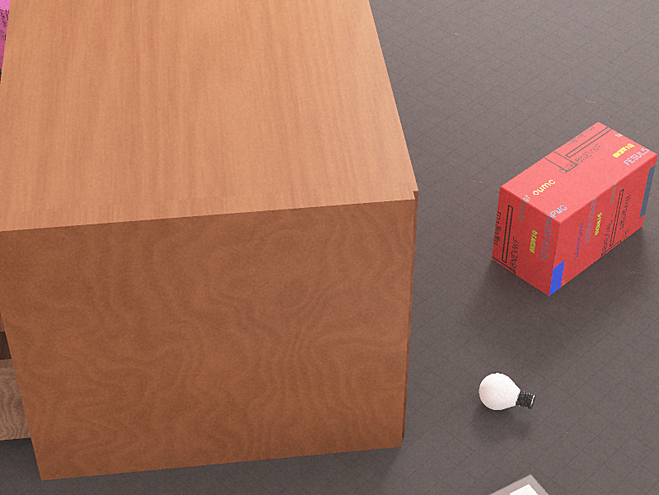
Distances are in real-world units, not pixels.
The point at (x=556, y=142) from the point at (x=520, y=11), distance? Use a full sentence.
The straight-line distance between the point at (x=556, y=142) and the point at (x=520, y=11) is 9 in.
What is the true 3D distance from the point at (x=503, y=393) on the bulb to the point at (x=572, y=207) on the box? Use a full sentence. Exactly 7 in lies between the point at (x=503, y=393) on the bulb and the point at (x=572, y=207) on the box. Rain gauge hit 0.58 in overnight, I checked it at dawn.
The direct distance between the point at (x=503, y=393) on the bulb and the point at (x=572, y=207) on the box works out to 7 in.
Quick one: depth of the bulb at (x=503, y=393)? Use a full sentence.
The bulb at (x=503, y=393) is at a depth of 40.1 in.
